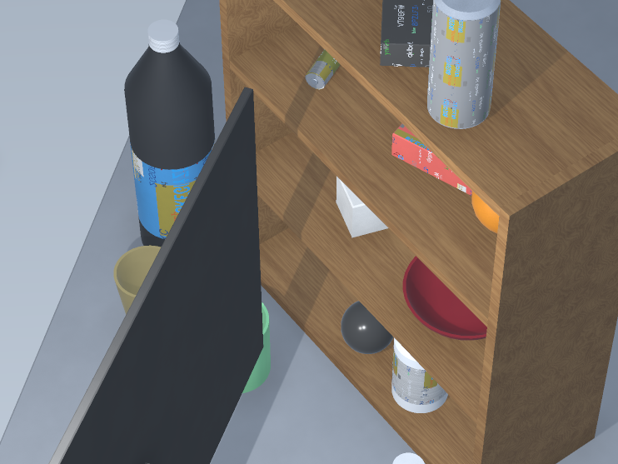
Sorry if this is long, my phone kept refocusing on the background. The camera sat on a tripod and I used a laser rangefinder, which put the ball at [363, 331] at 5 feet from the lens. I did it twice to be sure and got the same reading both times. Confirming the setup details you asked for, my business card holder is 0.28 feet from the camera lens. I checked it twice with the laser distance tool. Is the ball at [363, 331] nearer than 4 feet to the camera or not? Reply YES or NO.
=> NO
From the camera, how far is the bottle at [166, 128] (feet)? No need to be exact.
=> 5
